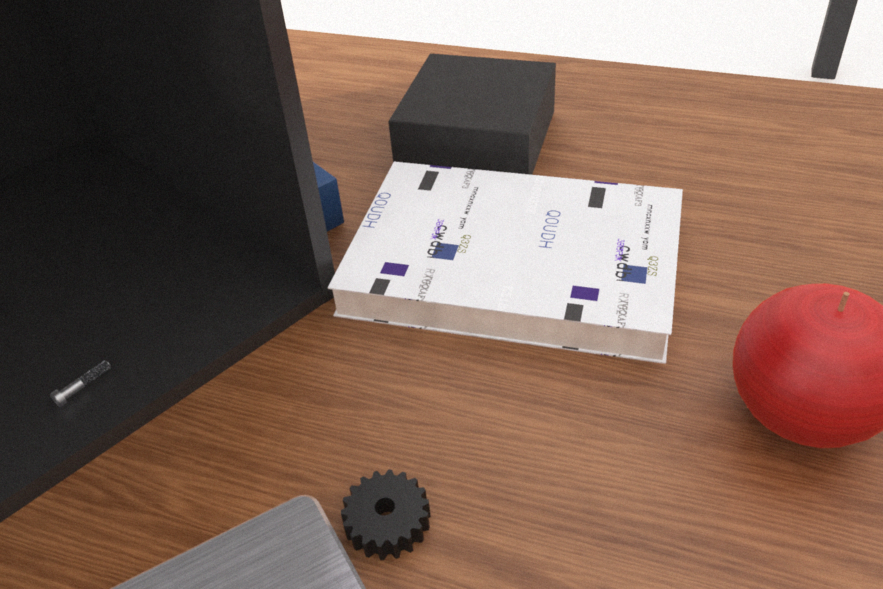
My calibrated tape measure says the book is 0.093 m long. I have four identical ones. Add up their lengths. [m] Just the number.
0.372
